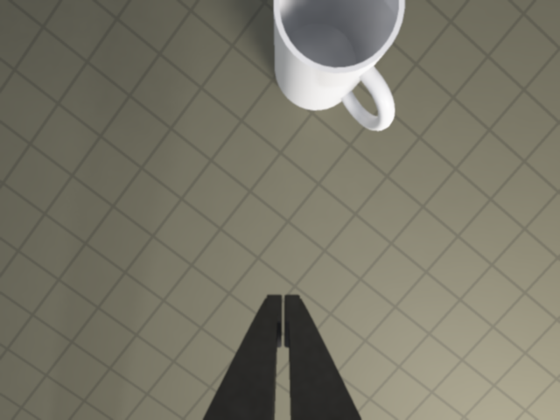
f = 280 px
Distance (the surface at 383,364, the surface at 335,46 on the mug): 29 cm
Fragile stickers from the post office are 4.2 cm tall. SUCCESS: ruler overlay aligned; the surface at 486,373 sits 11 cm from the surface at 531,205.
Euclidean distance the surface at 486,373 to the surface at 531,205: 11 cm
